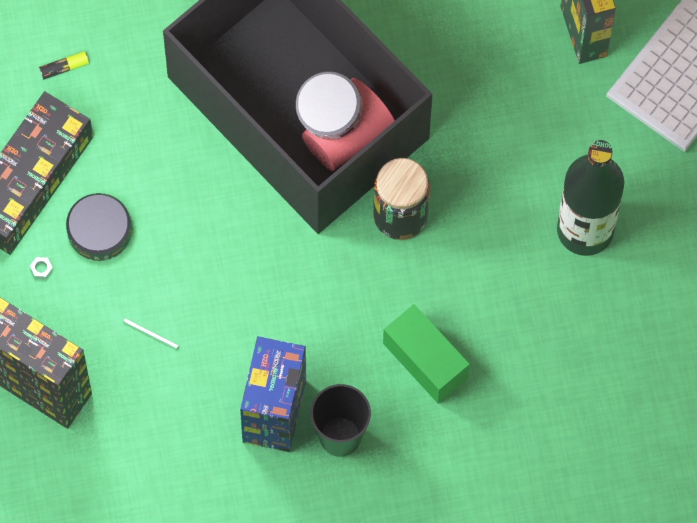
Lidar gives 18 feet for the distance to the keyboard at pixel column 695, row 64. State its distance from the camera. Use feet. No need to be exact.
18
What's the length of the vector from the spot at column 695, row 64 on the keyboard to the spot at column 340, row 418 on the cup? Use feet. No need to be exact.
2
